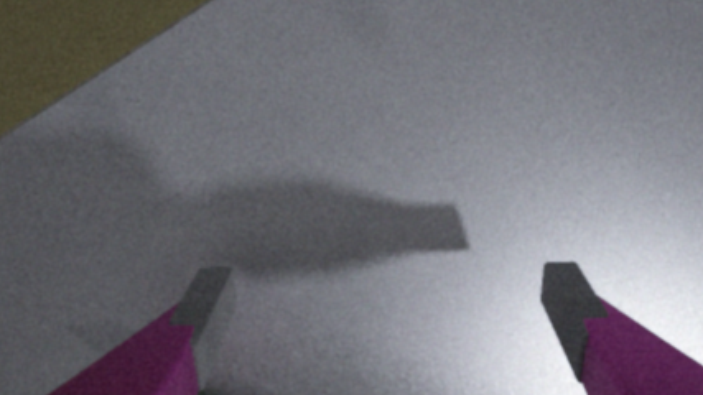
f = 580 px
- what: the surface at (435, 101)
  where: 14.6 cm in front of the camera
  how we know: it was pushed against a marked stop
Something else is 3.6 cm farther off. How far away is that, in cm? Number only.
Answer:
18.2
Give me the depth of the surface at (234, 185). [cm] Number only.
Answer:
14.3
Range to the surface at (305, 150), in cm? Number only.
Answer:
14.4
